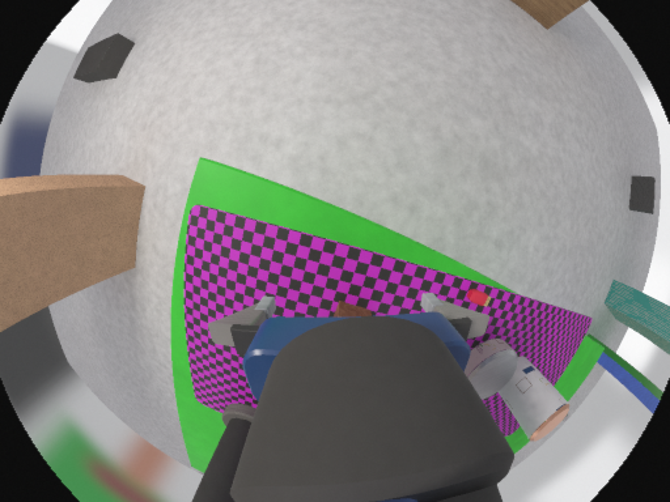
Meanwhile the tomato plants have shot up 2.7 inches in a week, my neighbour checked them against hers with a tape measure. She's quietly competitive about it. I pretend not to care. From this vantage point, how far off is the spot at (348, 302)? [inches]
8.4
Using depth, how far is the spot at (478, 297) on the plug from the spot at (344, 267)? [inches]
5.6
